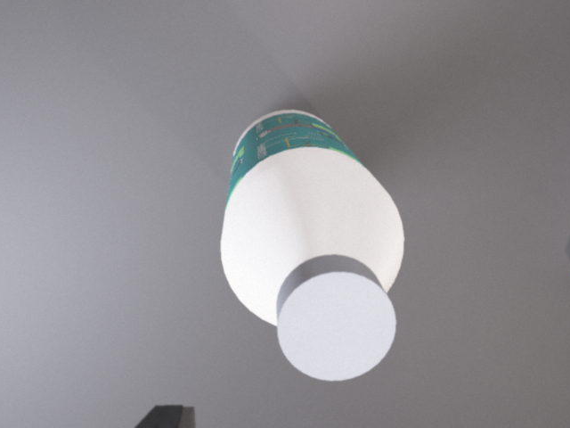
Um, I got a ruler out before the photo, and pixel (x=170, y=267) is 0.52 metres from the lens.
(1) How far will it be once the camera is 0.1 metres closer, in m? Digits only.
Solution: 0.42
